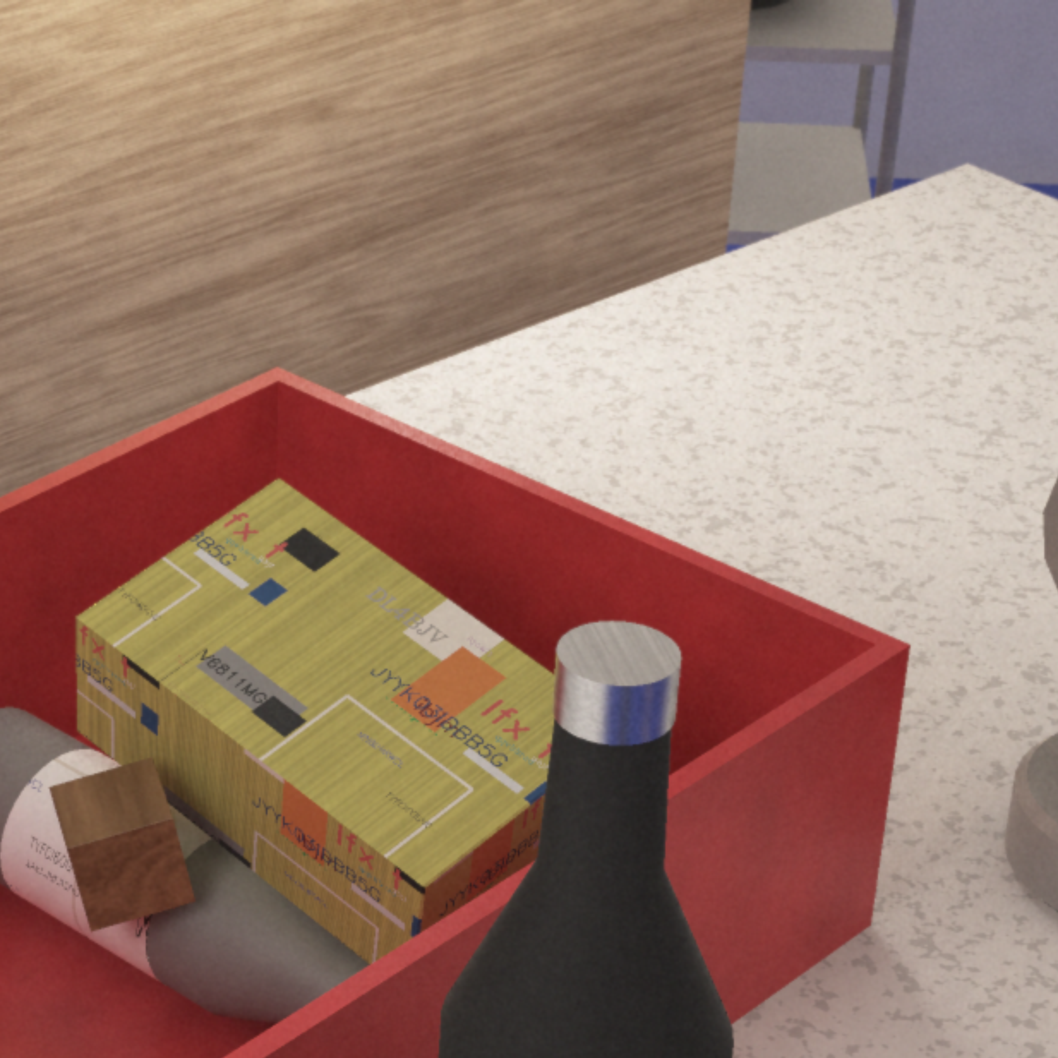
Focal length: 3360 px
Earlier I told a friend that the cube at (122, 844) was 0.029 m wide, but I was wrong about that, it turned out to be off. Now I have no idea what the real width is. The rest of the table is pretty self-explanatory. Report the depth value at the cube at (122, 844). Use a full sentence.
The depth of the cube at (122, 844) is 1.123 m.

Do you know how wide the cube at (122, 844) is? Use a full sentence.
The span of the cube at (122, 844) from edge to edge is 0.036 m.

